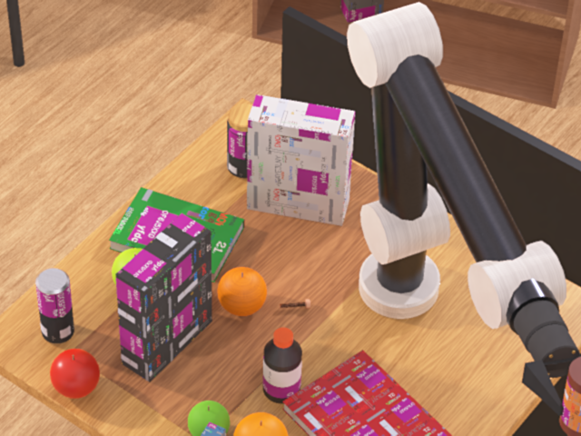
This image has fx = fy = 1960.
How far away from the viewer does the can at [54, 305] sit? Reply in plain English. The can at [54, 305] has a depth from the camera of 307 cm.
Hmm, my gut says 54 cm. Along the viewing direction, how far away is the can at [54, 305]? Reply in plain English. The can at [54, 305] is at a depth of 307 cm.
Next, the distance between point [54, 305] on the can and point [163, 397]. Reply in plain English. The 3D distance between point [54, 305] on the can and point [163, 397] comes to 22 cm.
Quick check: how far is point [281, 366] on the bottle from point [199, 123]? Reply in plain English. The direct distance between point [281, 366] on the bottle and point [199, 123] works out to 170 cm.
